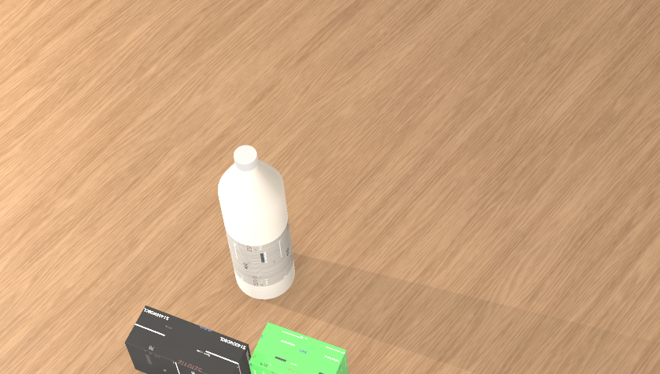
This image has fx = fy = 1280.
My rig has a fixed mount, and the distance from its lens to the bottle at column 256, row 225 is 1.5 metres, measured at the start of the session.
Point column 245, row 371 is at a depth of 1.56 metres.
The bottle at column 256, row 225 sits 1.5 metres from the camera.
